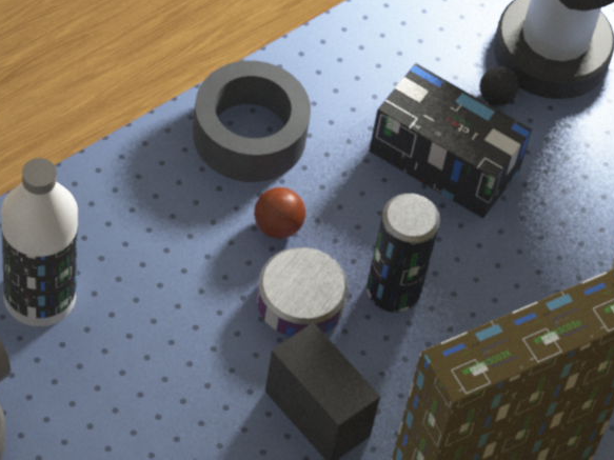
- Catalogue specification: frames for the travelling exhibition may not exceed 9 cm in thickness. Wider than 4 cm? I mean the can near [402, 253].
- yes
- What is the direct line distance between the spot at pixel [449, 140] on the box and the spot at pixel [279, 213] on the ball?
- 18 cm
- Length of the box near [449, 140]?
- 15 cm
